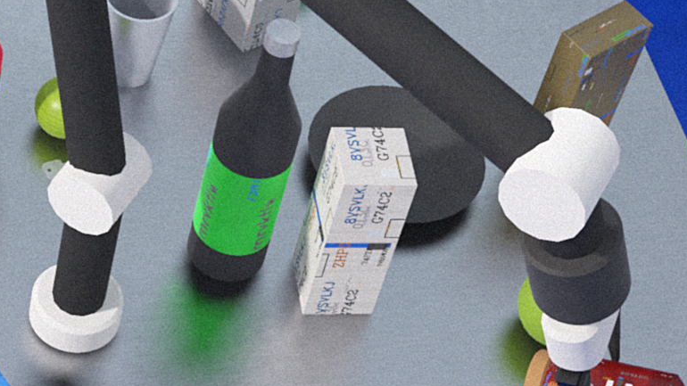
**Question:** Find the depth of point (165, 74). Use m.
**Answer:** The depth at point (165, 74) is 2.22 m.

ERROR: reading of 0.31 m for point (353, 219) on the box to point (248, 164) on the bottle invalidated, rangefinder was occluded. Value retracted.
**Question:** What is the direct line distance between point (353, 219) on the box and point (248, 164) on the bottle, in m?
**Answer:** The straight-line distance between point (353, 219) on the box and point (248, 164) on the bottle is 0.11 m.

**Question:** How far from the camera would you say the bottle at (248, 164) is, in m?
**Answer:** Seen from the camera, the bottle at (248, 164) lies at a depth of 1.94 m.

